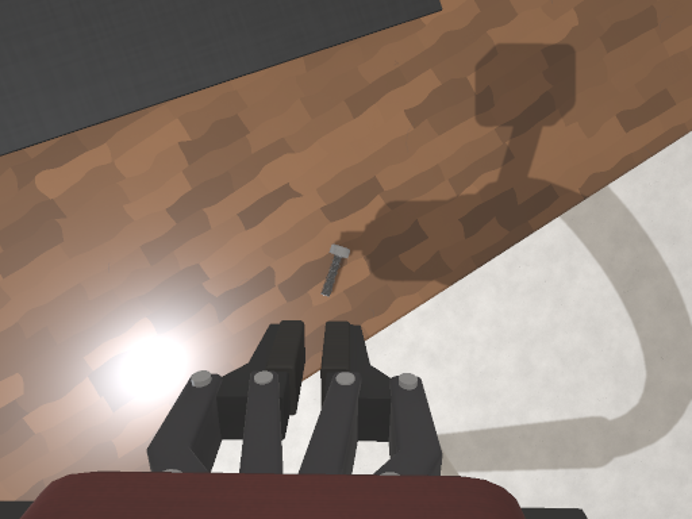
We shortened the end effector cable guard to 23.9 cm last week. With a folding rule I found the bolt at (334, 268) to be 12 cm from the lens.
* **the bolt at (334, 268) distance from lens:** 12 cm
